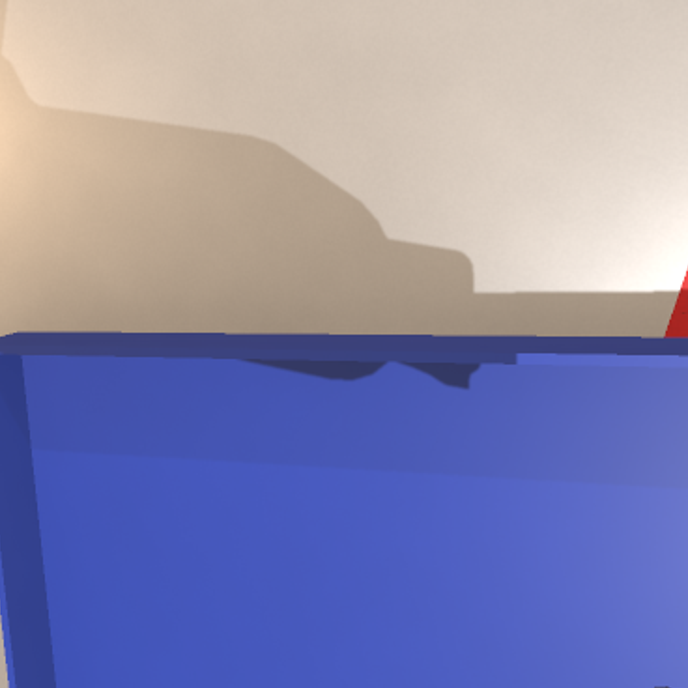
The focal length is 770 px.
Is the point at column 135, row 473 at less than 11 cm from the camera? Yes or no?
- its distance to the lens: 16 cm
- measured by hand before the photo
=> No
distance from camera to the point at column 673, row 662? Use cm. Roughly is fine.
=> 14 cm
